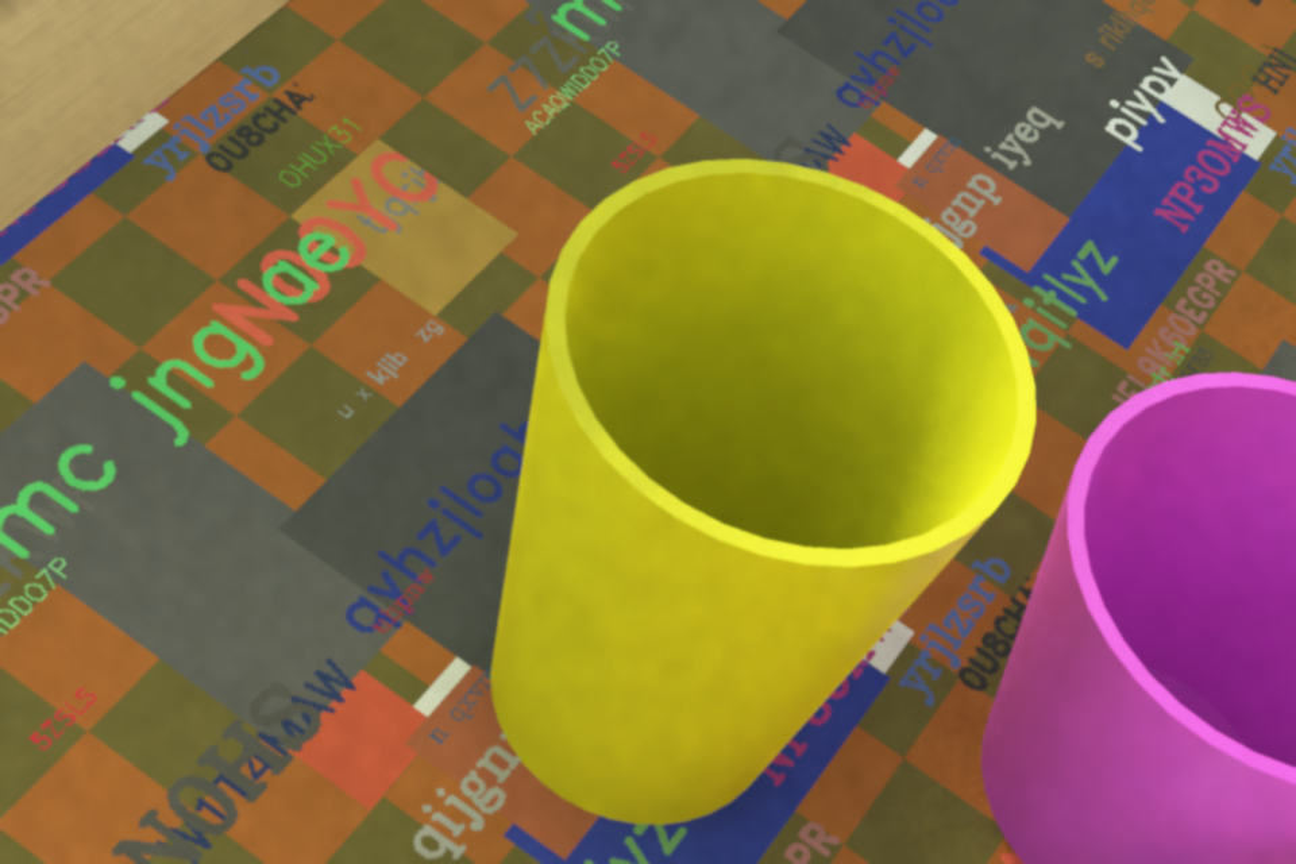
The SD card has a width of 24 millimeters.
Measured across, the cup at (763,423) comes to 76 millimeters.
